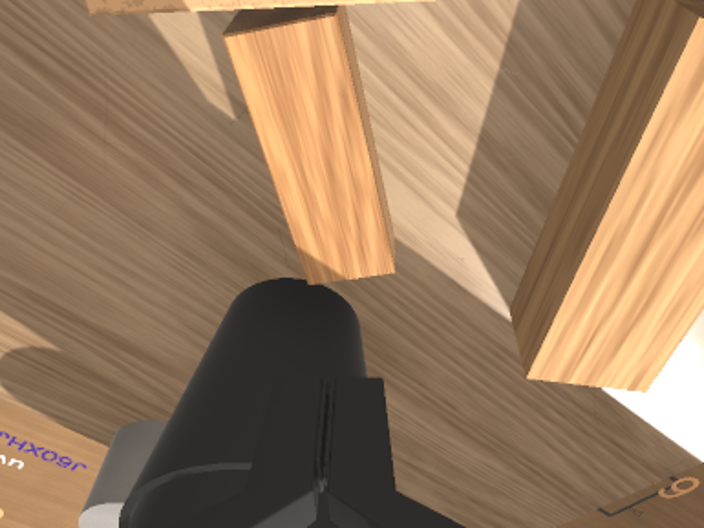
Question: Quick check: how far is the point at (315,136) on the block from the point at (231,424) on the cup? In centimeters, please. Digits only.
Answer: 9.2

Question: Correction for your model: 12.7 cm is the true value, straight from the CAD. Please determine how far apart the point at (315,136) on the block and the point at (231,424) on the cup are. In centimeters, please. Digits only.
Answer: 12.7

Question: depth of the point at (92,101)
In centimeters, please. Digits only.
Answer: 29.1

